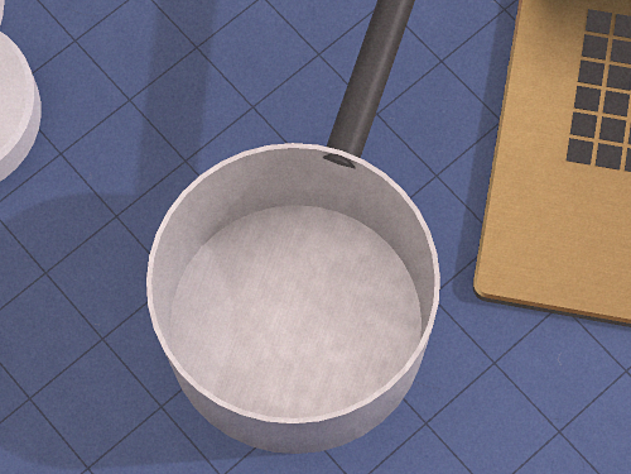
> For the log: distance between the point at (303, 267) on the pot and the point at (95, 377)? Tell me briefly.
About 149 millimetres apart.
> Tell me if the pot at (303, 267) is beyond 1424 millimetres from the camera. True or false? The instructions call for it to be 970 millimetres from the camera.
false
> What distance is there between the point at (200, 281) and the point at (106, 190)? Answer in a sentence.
It comes to 90 millimetres.
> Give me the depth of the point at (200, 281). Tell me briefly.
1036 millimetres.
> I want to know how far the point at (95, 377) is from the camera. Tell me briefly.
1020 millimetres.
